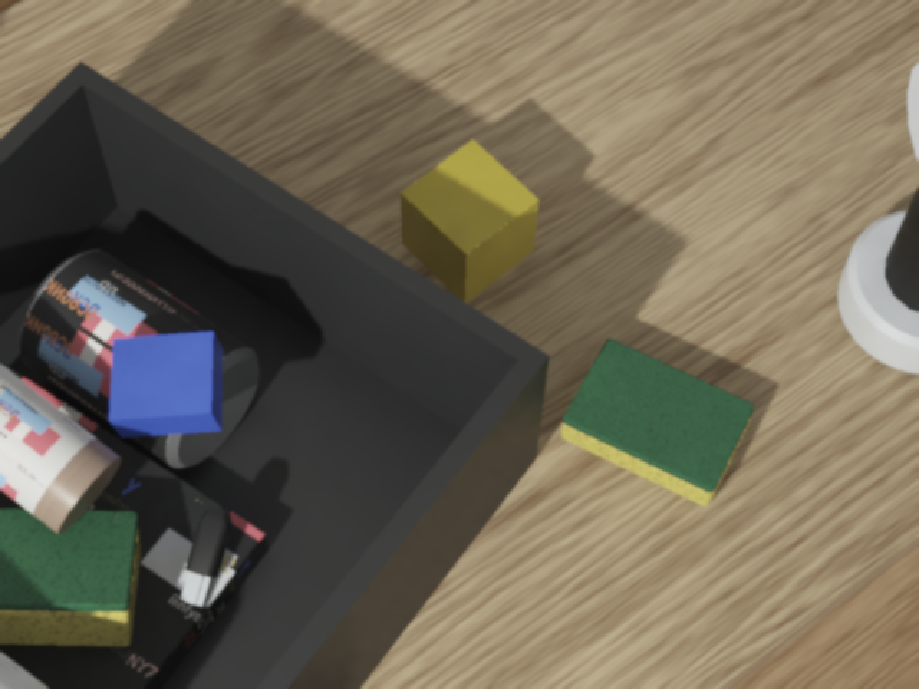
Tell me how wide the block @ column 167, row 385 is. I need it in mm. Roughly 54mm
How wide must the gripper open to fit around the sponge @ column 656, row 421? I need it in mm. Roughly 61mm
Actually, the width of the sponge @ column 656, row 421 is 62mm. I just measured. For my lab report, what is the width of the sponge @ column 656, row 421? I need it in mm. 62mm
